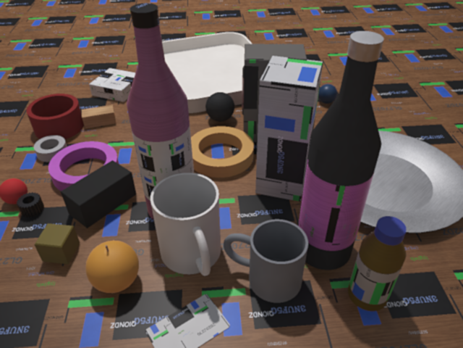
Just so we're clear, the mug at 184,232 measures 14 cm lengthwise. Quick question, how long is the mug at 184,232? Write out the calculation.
Real size = 14.0 cm, as given
So the length is 14.0 cm.
